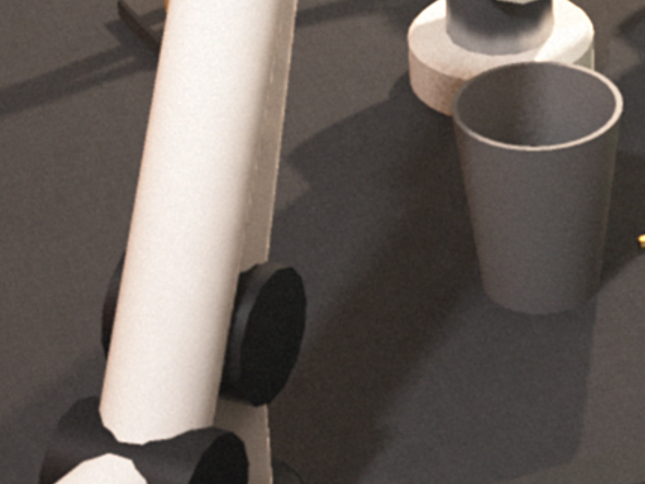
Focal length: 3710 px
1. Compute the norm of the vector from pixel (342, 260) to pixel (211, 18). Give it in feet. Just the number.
1.3
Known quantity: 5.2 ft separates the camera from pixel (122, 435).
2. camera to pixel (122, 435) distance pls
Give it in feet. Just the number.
5.2
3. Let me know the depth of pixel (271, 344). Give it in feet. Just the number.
5.3
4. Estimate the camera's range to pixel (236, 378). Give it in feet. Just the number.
5.3
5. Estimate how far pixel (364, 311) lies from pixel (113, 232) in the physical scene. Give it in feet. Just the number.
0.5
